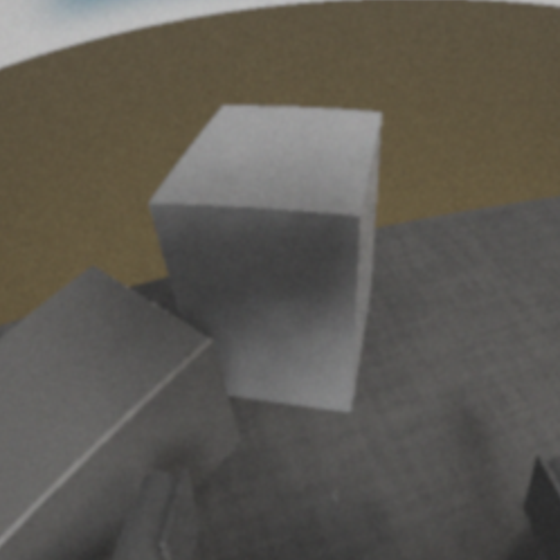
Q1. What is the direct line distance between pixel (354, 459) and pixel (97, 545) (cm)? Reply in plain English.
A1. 8 cm

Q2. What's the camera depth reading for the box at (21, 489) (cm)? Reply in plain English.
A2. Roughly 9.9 cm from the viewpoint.

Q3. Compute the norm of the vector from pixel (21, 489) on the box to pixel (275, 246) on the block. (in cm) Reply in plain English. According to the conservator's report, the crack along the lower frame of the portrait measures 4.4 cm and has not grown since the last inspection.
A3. Straight line: 8.2 cm.

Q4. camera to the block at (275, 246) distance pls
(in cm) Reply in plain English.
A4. Somewhere near 12.7 cm.

